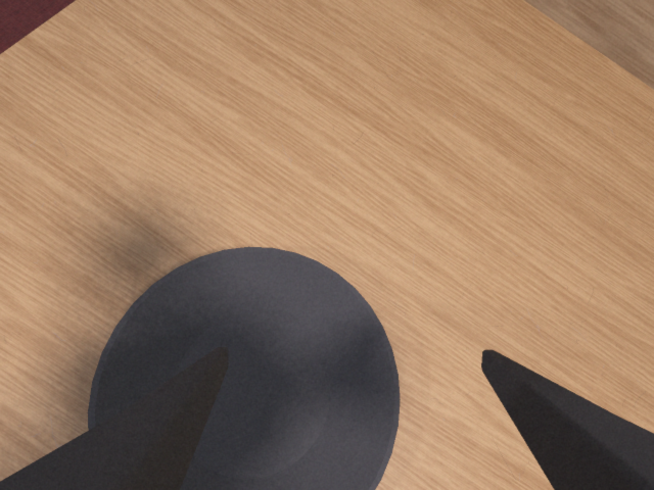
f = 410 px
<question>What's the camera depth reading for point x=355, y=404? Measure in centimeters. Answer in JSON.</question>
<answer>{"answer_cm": 22.6}</answer>
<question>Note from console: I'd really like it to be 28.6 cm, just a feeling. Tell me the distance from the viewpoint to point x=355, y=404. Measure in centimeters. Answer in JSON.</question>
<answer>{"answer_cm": 22.6}</answer>
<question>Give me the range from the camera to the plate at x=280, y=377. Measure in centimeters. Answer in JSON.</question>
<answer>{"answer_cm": 22.9}</answer>
